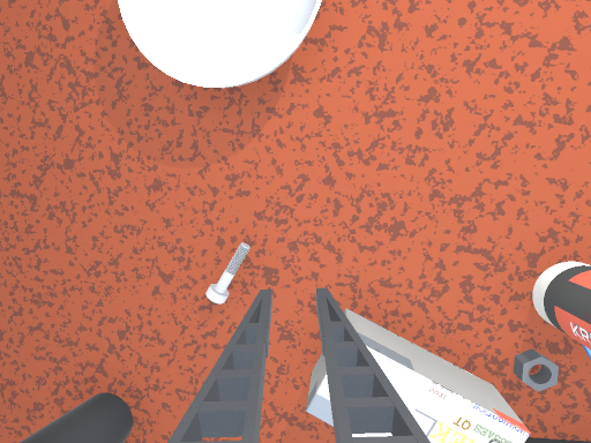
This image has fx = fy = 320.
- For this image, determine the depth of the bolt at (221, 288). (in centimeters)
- About 29 cm.
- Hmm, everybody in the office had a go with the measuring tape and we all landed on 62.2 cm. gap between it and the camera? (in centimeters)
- 62.2 cm from the camera.
